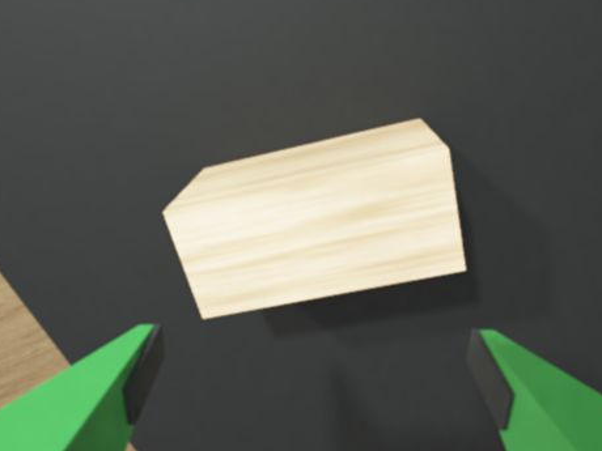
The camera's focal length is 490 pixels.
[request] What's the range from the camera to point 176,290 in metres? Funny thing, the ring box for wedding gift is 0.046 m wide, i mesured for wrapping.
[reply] Approximately 0.259 m
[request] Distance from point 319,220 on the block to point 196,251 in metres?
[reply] Approximately 0.048 m
